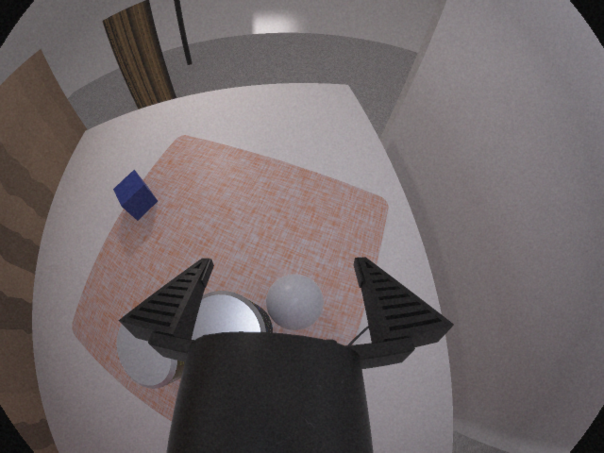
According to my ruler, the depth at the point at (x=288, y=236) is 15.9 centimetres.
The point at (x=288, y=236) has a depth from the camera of 15.9 centimetres.
